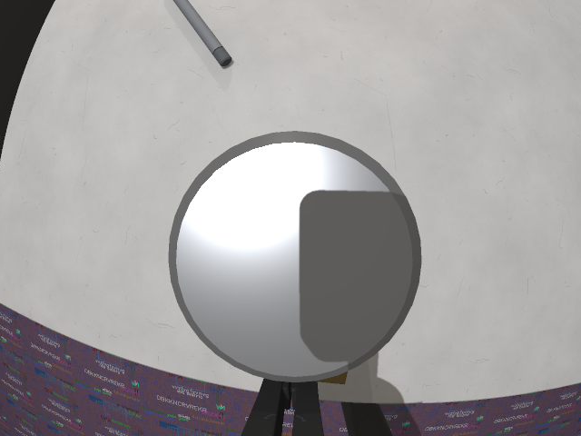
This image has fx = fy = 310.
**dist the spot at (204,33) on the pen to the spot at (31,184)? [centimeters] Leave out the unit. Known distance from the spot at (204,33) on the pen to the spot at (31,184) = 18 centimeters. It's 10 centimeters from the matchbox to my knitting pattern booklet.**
18

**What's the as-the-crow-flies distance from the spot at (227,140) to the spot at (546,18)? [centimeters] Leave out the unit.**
31

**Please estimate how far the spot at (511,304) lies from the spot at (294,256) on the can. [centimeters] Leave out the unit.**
20

